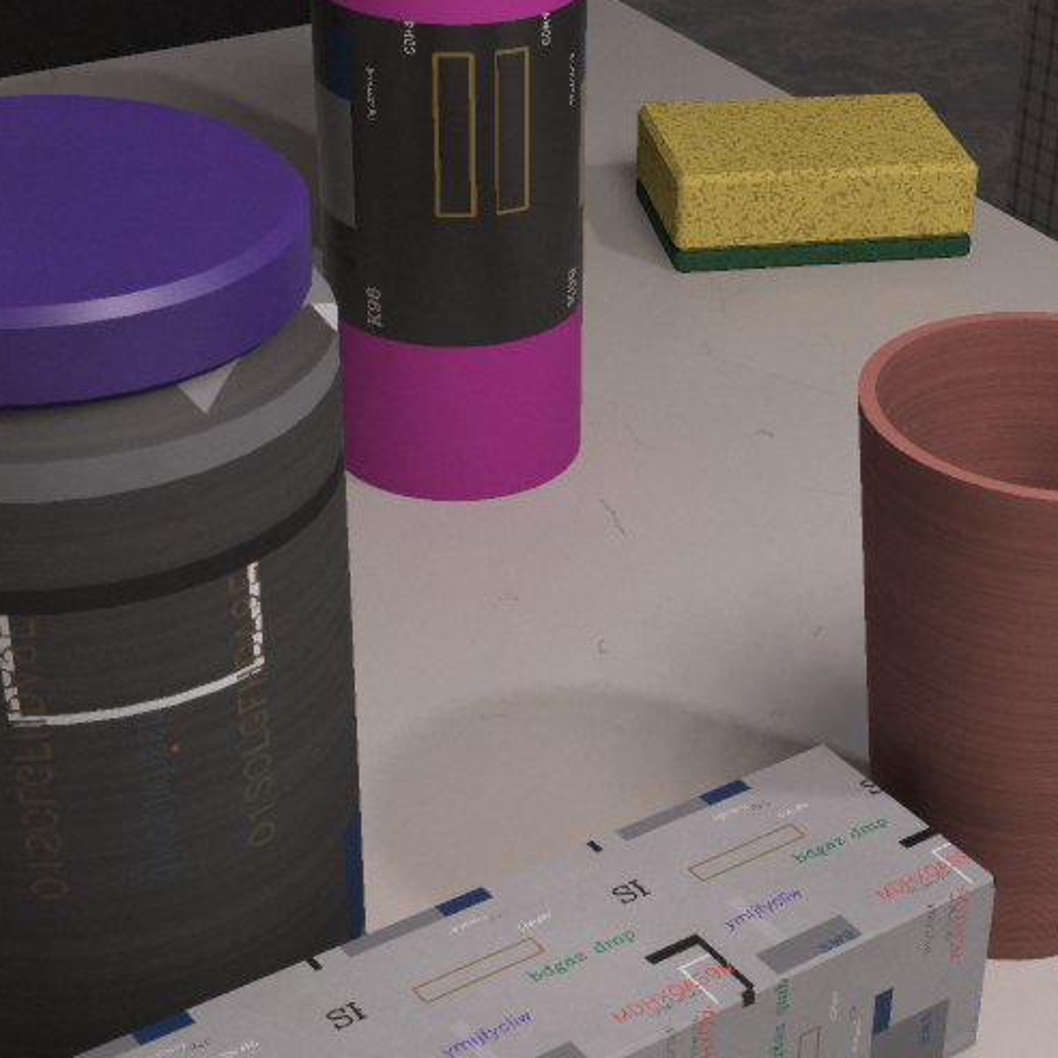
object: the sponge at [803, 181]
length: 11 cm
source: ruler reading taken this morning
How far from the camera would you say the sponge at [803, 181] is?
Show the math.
Physical size ≈ 11.0 cm (from the question)
Opposite edges: (637, 189), (976, 175)
Size in pixels = √((976 - 637)² + (189 - 175)²) = 339 px
Focal length ≈ 2520 px
Depth = focal length × physical size / size in pixels = 2520 × 11.0 / 339 = 81.8 cm
